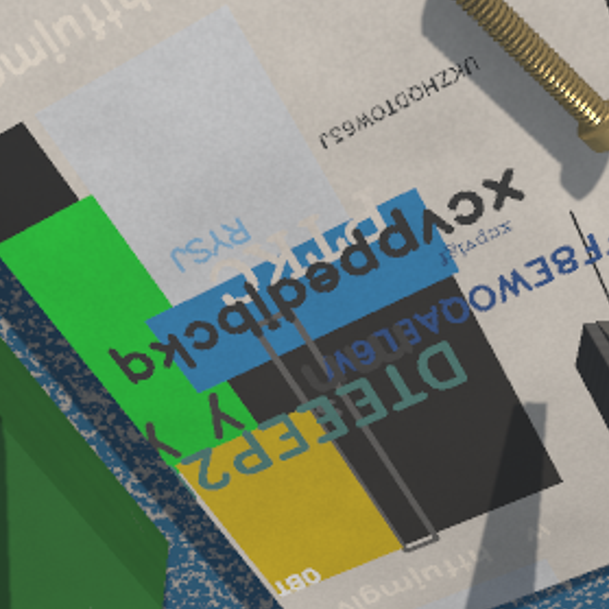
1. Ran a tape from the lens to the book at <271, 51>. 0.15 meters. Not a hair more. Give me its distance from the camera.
0.15 meters
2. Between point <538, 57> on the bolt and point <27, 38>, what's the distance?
approx. 0.091 meters
